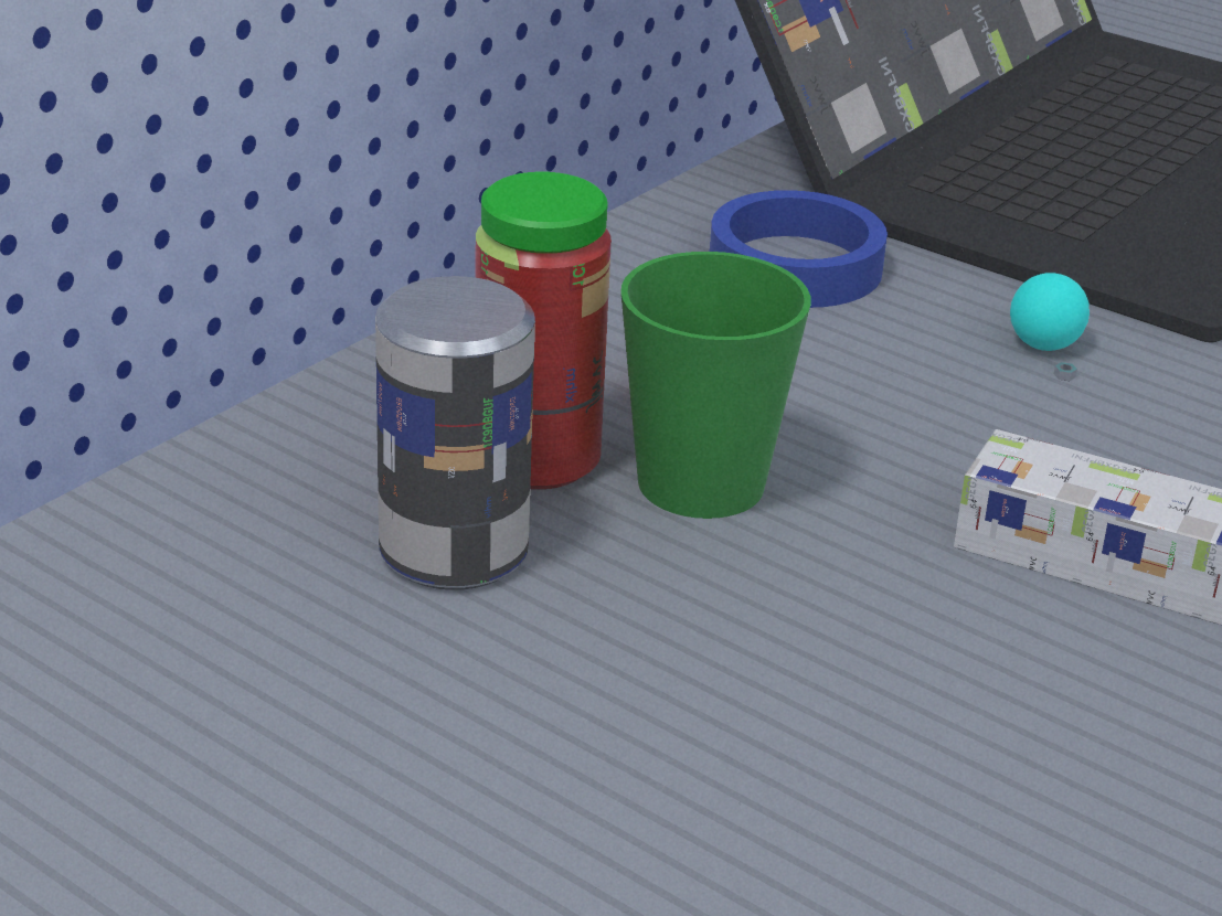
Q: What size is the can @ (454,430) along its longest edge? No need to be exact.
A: Along its longest axis, the can @ (454,430) measures 0.13 meters.
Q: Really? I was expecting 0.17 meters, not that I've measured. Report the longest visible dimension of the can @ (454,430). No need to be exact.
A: Along its longest axis, the can @ (454,430) measures 0.13 meters.
